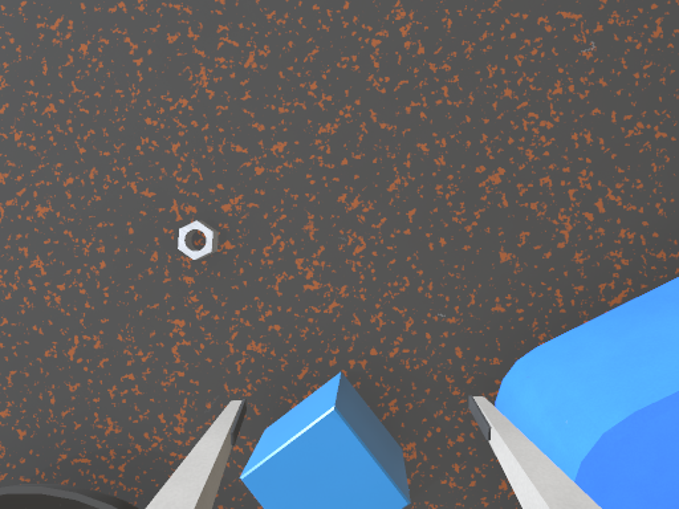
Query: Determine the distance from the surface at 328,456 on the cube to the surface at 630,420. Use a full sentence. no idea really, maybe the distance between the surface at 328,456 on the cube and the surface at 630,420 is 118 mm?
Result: Going straight from the surface at 328,456 on the cube to the surface at 630,420 covers 103 mm.
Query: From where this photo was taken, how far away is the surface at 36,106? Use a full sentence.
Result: Relative to the camera, the surface at 36,106 sits at a depth of 229 mm.
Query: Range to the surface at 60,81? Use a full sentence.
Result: Relative to the camera, the surface at 60,81 sits at a depth of 228 mm.
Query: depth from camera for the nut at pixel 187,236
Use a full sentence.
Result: The nut at pixel 187,236 is at a depth of 221 mm.
